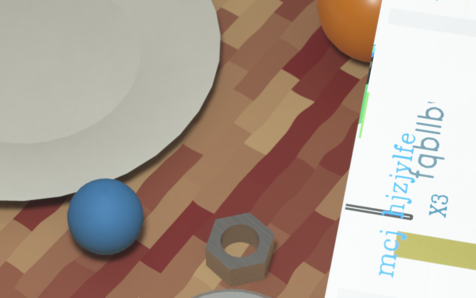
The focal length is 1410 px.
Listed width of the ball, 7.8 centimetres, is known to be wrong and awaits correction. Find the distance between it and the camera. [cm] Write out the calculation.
True size ≈ 3.9 cm
Edge pixels: (67, 216), (143, 216)
Size in the image = 143 - 67 = 76 px
Distance from the camera = focal length · true size / size in the image = 1410 · 3.9 / 76 = 72.4 cm
